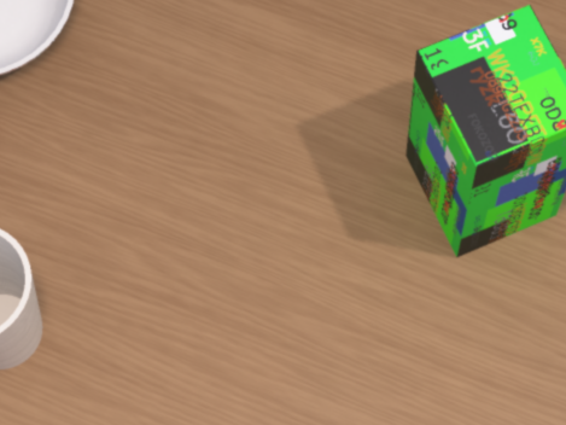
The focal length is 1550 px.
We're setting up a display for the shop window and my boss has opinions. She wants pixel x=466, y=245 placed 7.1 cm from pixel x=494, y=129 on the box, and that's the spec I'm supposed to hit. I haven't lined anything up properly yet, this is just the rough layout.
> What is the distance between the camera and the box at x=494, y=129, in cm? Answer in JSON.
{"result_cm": 76.4}
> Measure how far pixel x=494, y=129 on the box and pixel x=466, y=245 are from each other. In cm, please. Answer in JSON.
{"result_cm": 12.3}
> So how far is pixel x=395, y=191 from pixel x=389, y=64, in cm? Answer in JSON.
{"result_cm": 8.2}
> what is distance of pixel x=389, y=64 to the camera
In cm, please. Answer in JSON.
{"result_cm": 93.1}
